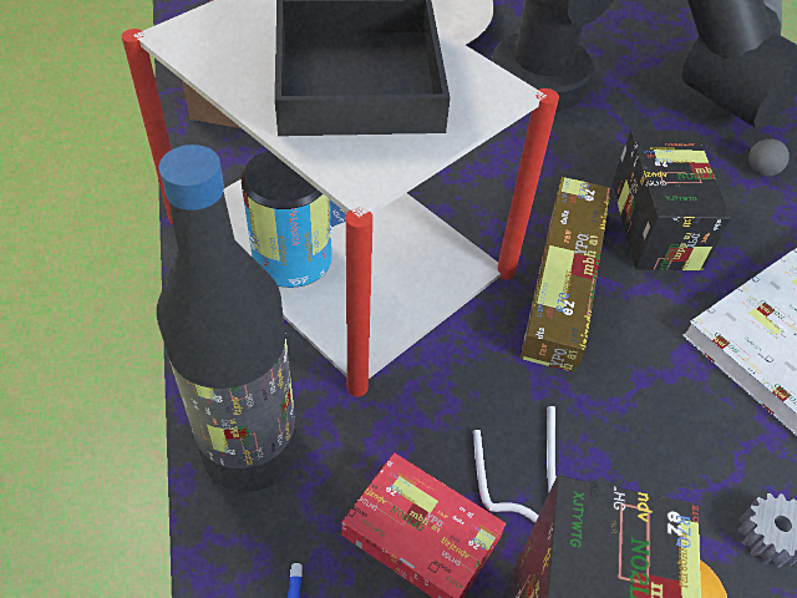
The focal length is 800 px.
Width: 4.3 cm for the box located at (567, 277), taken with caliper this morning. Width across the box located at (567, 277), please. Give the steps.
Physical size = 4.3 cm (as stated)
There's nothing to calculate: the width is 4.3 cm.
